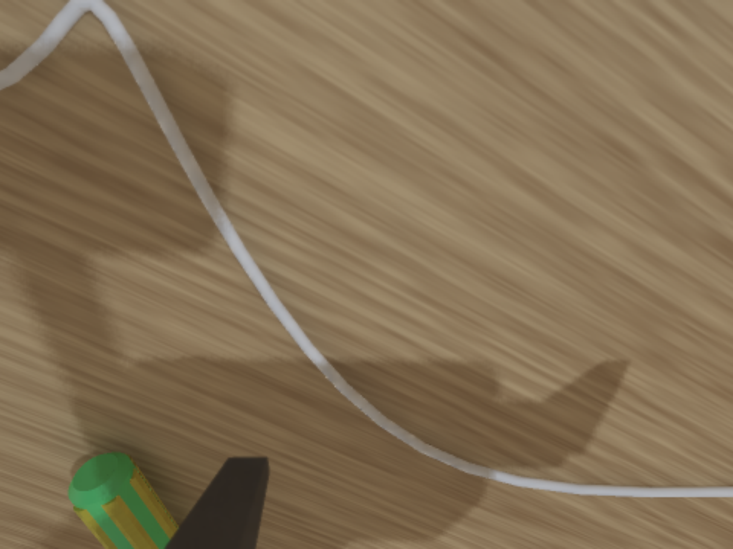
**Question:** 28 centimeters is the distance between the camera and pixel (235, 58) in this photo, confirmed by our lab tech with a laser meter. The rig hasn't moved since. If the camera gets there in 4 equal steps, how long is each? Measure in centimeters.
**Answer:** 7 centimeters

